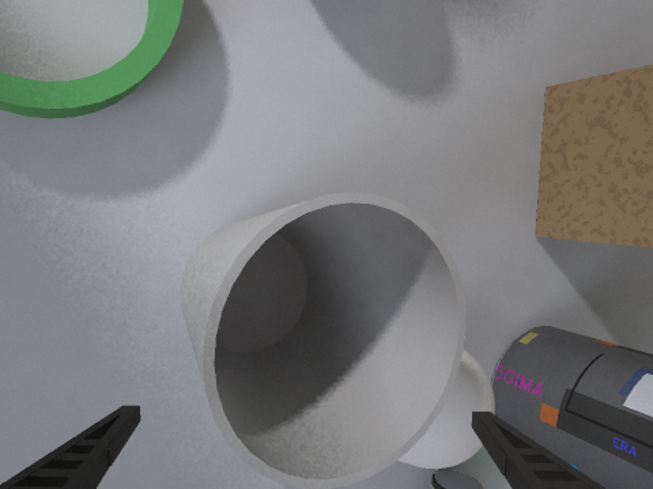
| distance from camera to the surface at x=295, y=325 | 22.7 cm |
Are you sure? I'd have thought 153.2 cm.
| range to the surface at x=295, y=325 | 22.7 cm |
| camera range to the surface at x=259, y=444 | 14.4 cm |
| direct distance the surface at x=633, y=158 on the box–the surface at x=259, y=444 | 22.2 cm |
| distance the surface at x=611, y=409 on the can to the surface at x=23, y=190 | 26.3 cm |
